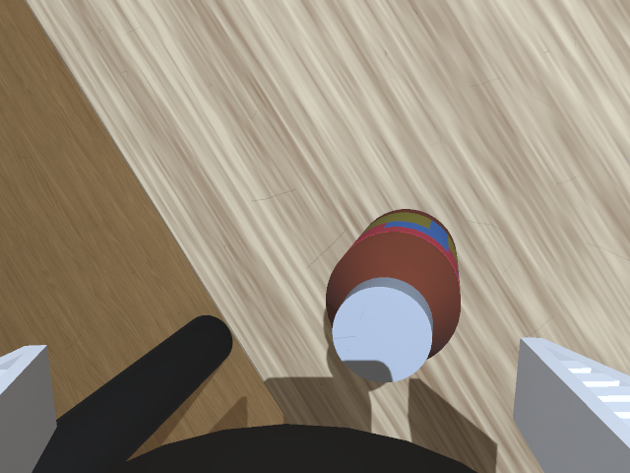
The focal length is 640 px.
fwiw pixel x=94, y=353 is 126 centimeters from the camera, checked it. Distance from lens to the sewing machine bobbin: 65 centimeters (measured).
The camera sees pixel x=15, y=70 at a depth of 120 centimeters.
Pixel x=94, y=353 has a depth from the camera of 126 centimeters.
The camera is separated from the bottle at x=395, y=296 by 21 centimeters.
